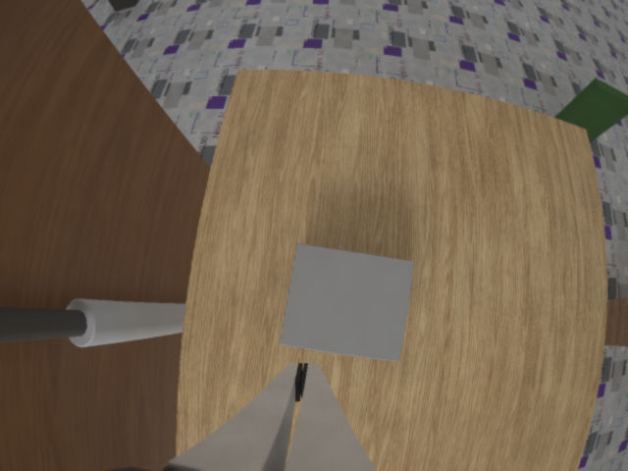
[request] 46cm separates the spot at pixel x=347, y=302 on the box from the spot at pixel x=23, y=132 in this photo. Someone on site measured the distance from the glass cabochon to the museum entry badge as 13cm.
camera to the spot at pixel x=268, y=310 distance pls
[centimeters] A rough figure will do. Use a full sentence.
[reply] Relative to the camera, the spot at pixel x=268, y=310 sits at a depth of 38cm.
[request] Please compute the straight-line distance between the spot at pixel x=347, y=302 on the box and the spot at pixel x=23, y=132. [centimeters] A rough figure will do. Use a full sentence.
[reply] Taking depth into account, the spot at pixel x=347, y=302 on the box and the spot at pixel x=23, y=132 are 46cm apart.
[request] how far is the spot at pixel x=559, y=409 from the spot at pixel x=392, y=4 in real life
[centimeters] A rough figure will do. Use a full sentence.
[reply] In the real scene, the spot at pixel x=392, y=4 and the spot at pixel x=559, y=409 are separated by 161cm, point to point.
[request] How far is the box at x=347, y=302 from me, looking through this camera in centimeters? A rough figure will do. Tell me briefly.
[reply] The box at x=347, y=302 sits 32cm from the camera.
